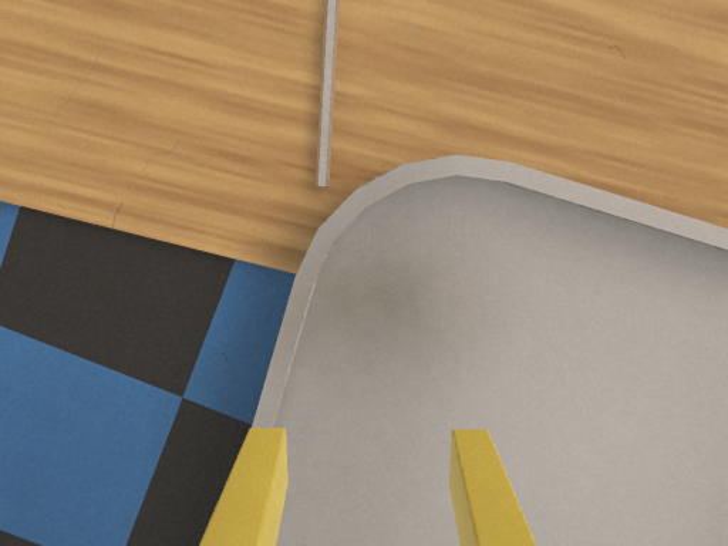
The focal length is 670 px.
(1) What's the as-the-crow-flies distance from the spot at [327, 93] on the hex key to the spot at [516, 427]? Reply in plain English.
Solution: approx 9.2 cm
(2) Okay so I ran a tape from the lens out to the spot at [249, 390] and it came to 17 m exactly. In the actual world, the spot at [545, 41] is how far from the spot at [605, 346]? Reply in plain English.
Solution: It's about 7.3 cm.
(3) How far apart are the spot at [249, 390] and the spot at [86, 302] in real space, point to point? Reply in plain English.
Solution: Roughly 4.6 cm in a straight line.
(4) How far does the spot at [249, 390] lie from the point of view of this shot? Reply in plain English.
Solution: It looks closer to 17 cm, so I'd double-check that 17 m.
